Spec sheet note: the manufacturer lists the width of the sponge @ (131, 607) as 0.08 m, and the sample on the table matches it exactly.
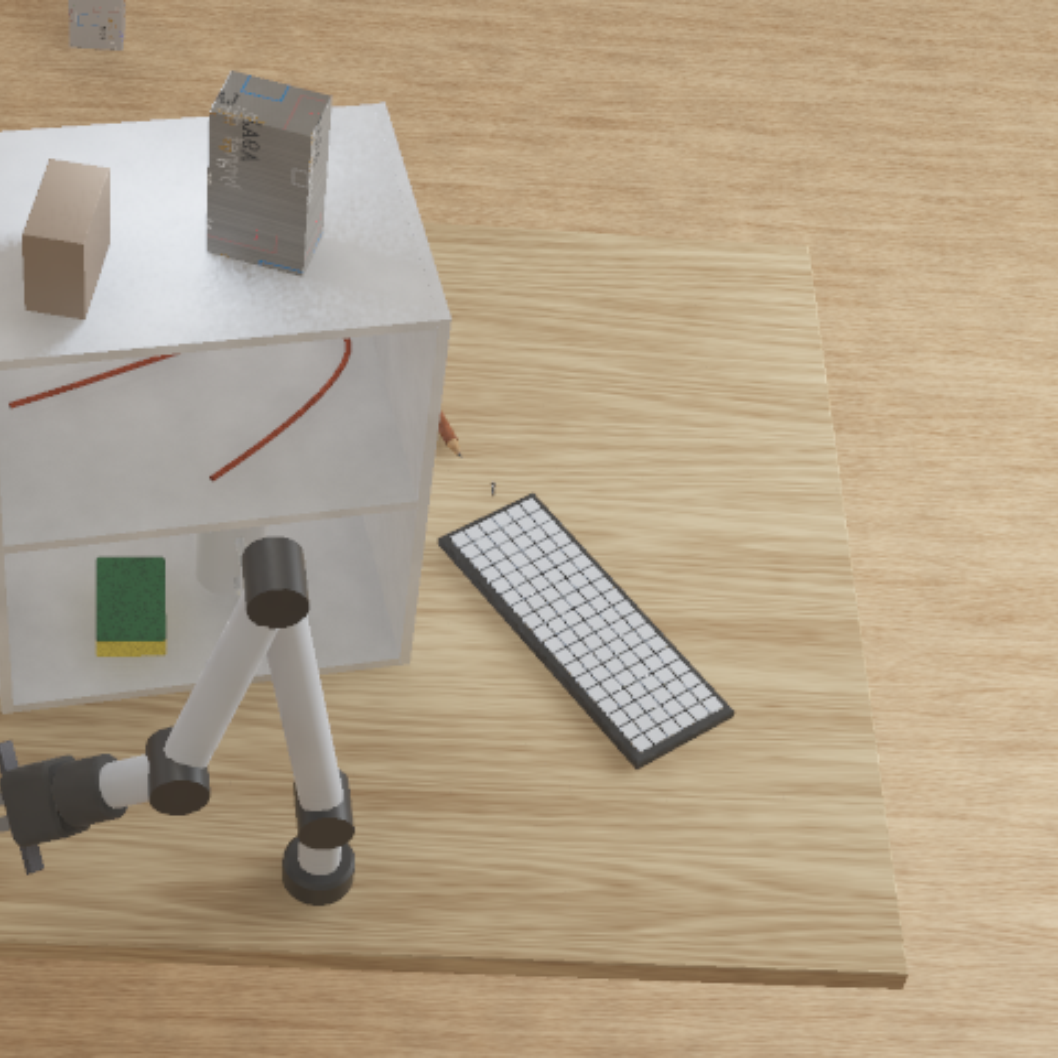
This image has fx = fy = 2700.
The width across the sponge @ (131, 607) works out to 0.08 m.
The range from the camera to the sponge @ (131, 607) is 3.19 m.
